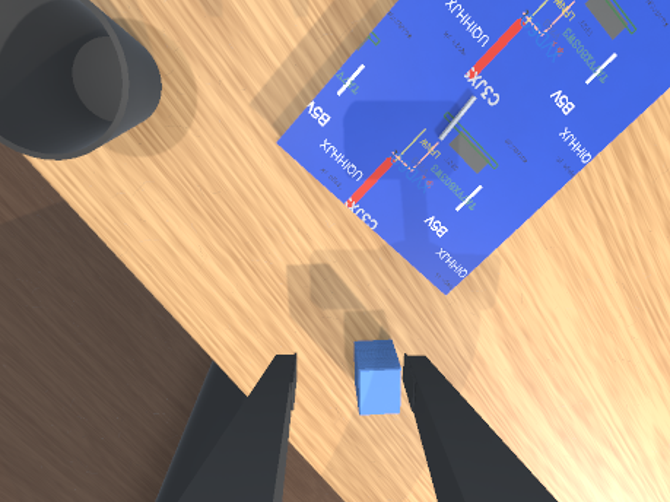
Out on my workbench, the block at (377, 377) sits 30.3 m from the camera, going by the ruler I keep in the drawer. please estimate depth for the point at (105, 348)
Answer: 56.1 centimetres
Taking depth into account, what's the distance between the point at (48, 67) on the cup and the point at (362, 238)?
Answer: 22.3 centimetres
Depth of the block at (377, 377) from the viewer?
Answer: I think there's been a mix-up: it looks like 30.3 centimetres, not 30.3 m.
